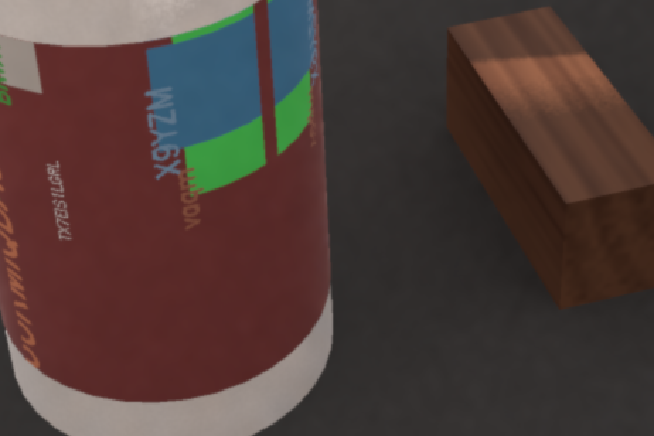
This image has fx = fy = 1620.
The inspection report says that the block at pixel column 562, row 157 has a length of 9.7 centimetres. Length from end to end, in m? The answer is 0.097 m.
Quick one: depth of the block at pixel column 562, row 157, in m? The depth is 0.445 m.
